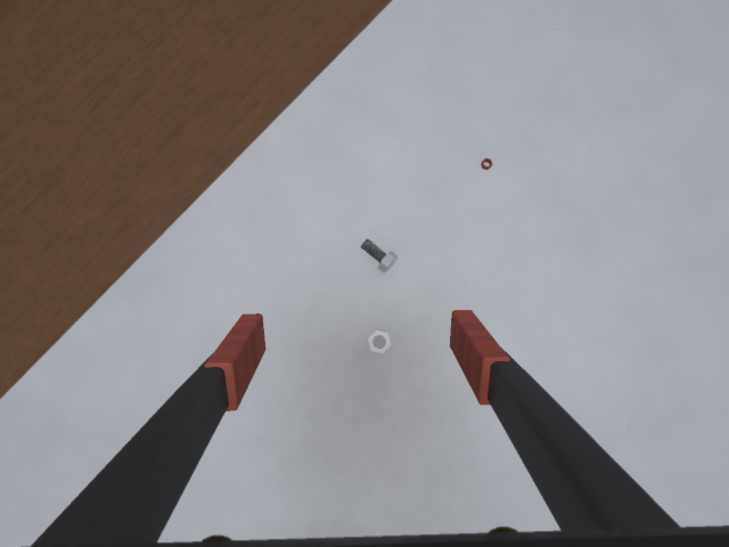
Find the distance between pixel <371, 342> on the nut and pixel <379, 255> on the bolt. 8.1 centimeters.
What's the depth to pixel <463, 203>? 36.8 centimeters.
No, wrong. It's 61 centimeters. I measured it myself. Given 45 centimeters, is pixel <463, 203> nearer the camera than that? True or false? False.
